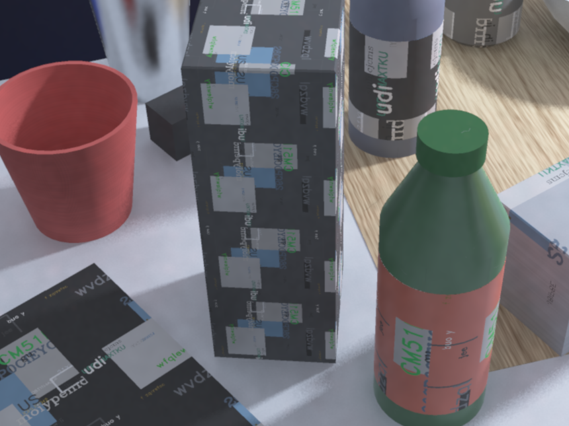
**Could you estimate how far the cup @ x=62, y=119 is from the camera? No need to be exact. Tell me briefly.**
68 cm or so.

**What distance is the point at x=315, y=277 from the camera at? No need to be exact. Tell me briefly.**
About 54 cm.

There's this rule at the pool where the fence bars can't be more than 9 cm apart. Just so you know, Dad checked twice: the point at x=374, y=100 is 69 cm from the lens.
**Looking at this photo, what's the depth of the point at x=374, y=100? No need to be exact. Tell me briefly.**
It's 69 cm, as stated.

